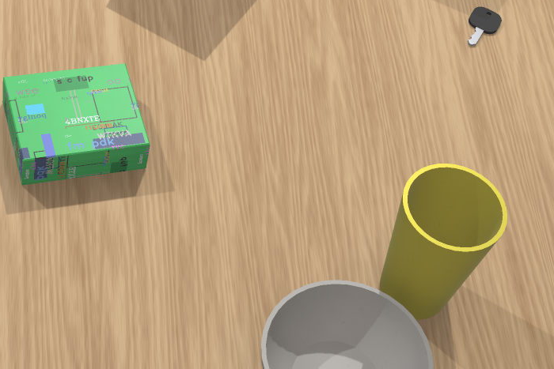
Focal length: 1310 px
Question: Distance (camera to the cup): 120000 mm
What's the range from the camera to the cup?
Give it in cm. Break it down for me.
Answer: 120000 mm can't be right, so I'll go by the picture.
Physical span ≈ 10.3 cm
Opposite edges: (385, 293), (480, 175)
Span in pixels = √((480 − 385)² + (293 − 175)²) = 151 px
Depth = focal length × physical span ÷ span in pixels = 1310 × 10.3 ÷ 151 = 89.4 cm
